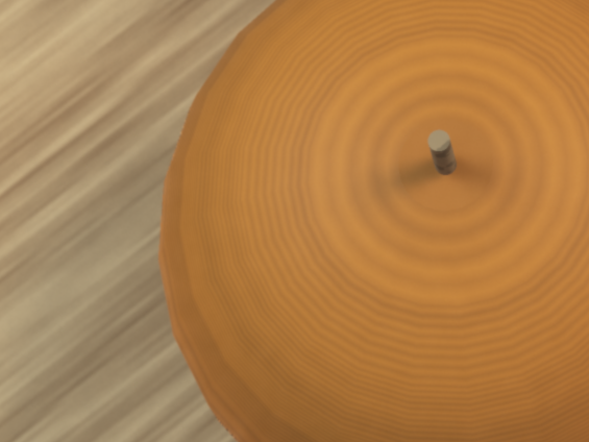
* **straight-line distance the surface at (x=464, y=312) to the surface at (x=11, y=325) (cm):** 9.5
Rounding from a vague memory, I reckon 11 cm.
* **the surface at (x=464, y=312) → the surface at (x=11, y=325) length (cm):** 9.5
